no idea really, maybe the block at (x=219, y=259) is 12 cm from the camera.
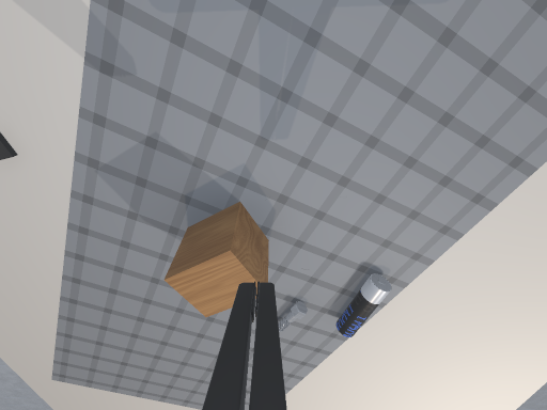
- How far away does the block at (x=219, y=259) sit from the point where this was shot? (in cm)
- roughly 14.3 cm
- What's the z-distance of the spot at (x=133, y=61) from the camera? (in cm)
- roughly 13.7 cm
